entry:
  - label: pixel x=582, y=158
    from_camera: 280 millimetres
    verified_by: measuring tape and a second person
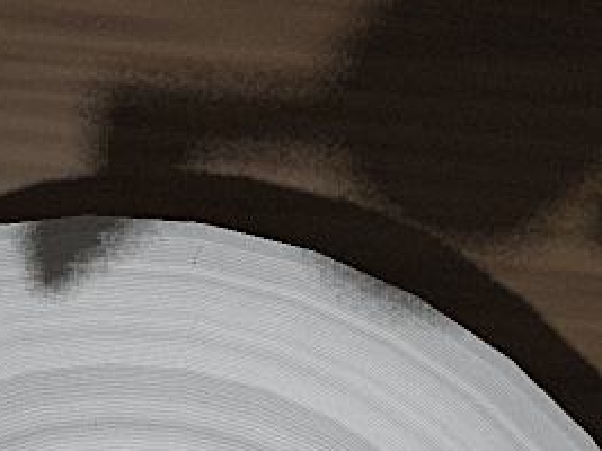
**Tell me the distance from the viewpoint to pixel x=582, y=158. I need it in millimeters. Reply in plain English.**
Seen from the camera, pixel x=582, y=158 lies at a depth of 280 millimetres.

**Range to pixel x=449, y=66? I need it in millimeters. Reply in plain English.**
The camera sees pixel x=449, y=66 at a depth of 279 millimetres.

